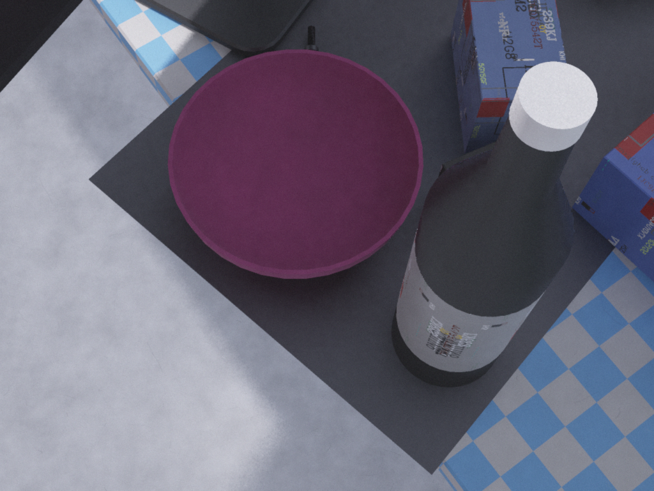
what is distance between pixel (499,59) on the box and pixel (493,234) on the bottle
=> 10 inches.
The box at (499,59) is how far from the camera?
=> 24 inches.
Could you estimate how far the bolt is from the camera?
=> 27 inches.
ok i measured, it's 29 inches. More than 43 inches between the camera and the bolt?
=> Nope.
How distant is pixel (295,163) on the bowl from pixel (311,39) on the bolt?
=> 5 inches.
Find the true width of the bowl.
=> 7 inches.
